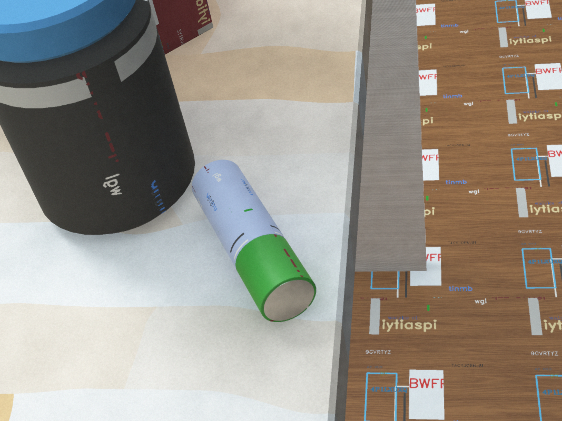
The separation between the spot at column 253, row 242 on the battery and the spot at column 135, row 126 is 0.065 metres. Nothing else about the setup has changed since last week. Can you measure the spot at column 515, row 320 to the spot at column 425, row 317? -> Going straight from the spot at column 515, row 320 to the spot at column 425, row 317 covers 0.152 metres.
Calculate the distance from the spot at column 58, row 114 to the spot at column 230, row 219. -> A string stretched from the spot at column 58, row 114 to the spot at column 230, row 219 would measure 0.076 metres.
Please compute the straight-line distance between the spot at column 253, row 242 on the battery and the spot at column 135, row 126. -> Straight-line distance, the spot at column 253, row 242 on the battery to the spot at column 135, row 126: 0.065 metres.
